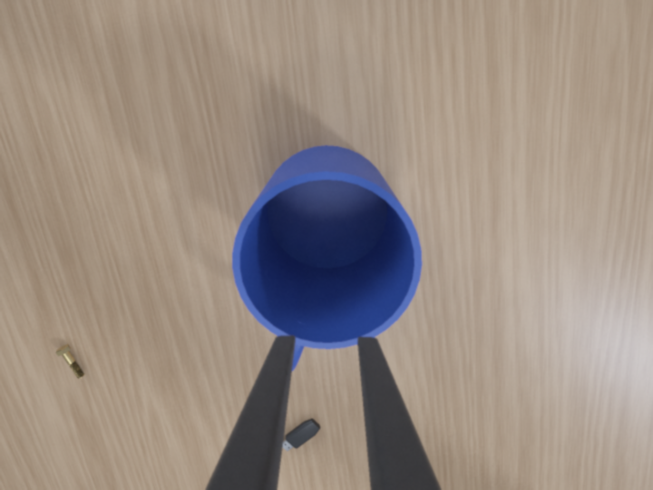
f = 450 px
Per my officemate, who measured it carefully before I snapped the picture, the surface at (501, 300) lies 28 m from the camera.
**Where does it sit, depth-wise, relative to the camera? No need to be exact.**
I think there's been a mix-up: it looks like 28 cm, not 28 m.

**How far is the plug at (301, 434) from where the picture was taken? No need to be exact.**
31 cm

